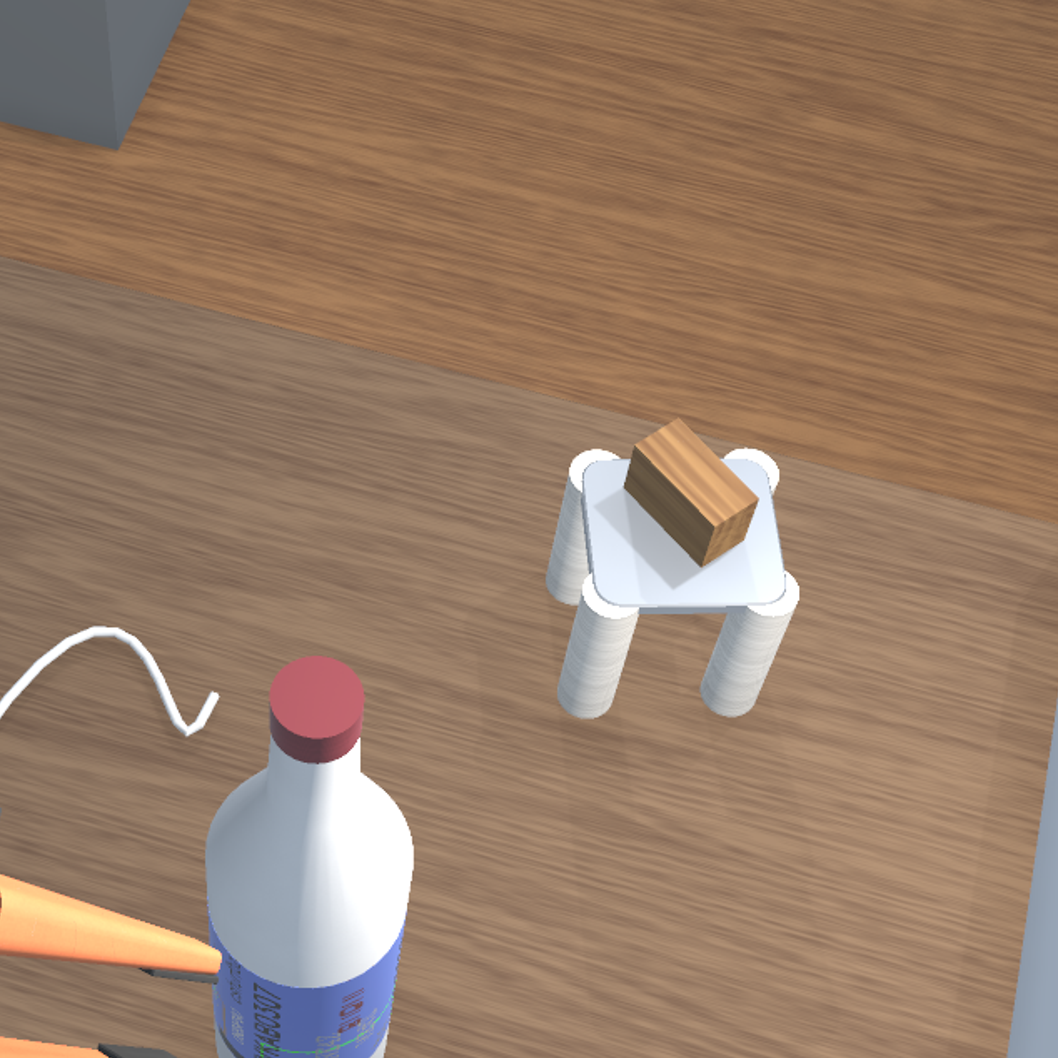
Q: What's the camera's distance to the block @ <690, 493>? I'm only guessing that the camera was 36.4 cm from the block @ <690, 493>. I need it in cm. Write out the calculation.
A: Real size ≈ 6.3 cm
Edge pixels: (639, 442), (738, 541)
Apparent size = √((738 − 639)² + (541 − 442)²) = 140 px
Focal length ≈ 2040 px
Distance = focal length × real size / apparent size = 2040 × 6.3 / 140 = 91.8 cm
